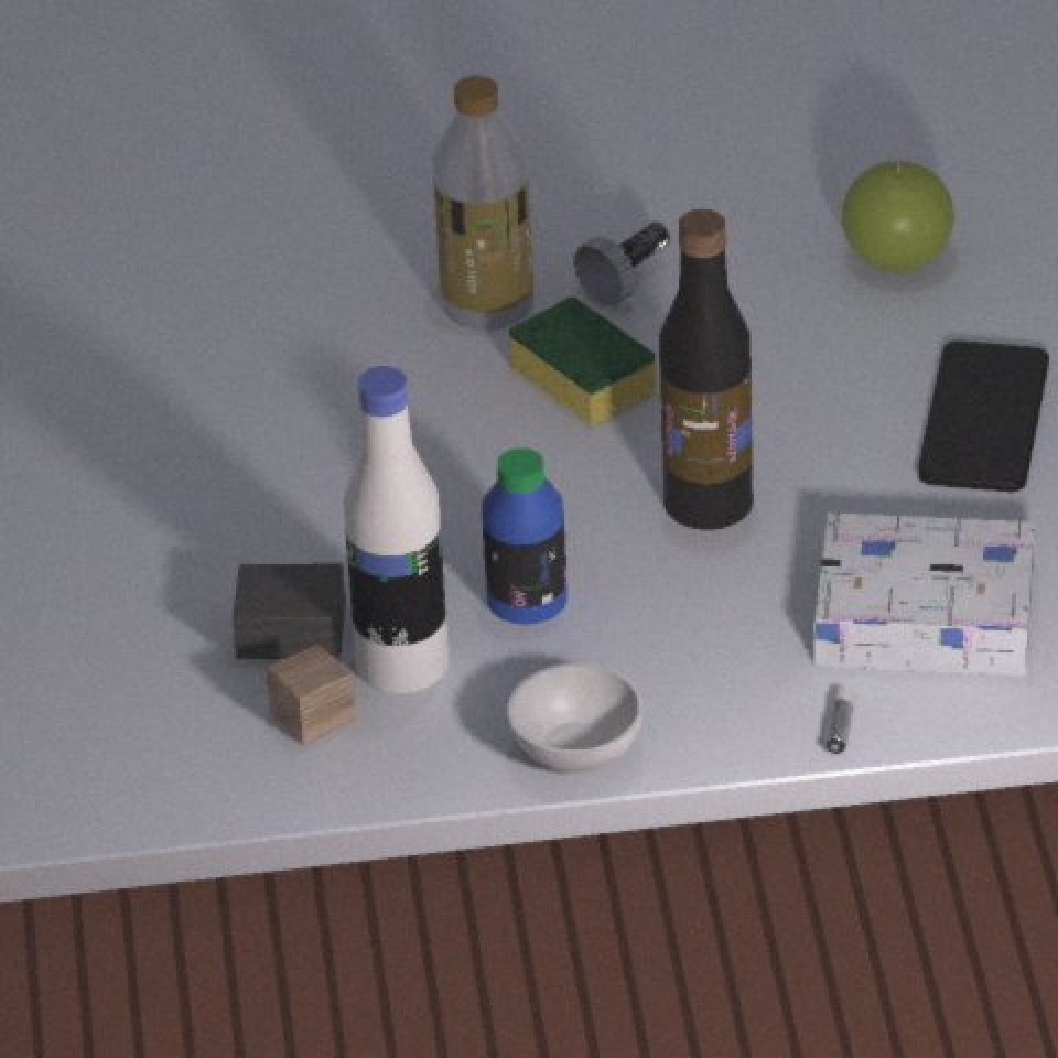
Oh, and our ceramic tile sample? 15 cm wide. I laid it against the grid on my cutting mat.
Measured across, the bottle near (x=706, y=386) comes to 6 cm.
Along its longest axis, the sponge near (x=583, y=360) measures 10 cm.
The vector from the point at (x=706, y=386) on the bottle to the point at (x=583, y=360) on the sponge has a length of 19 cm.
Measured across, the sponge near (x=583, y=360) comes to 7 cm.
